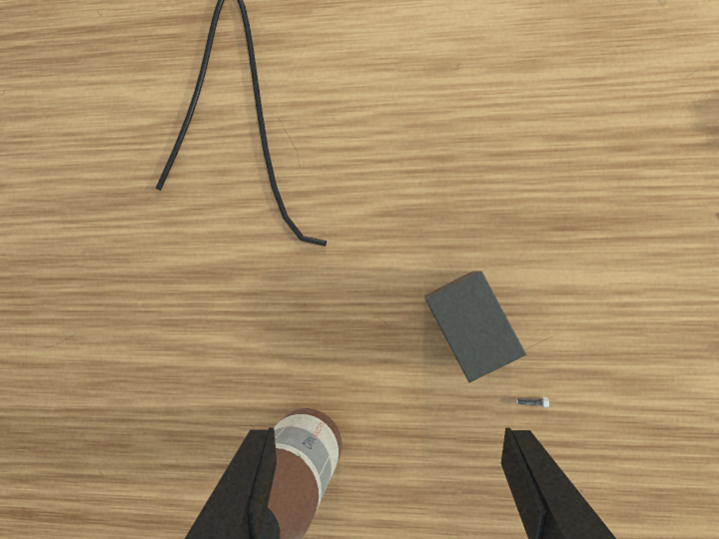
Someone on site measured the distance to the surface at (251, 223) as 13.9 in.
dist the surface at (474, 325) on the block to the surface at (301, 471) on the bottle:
4.8 in
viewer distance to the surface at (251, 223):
13.9 in
